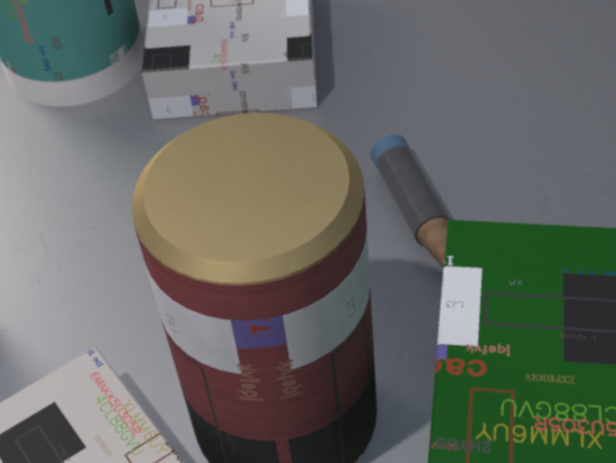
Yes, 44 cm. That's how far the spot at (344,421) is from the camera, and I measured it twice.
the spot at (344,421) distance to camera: 44 cm
